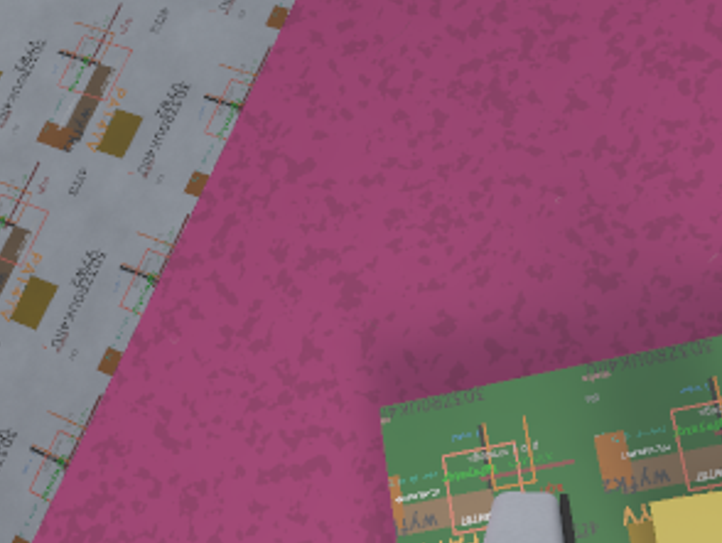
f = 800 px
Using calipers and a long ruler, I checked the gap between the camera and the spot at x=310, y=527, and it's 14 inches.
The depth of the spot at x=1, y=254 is 68.9 inches.
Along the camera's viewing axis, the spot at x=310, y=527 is 14 inches out.
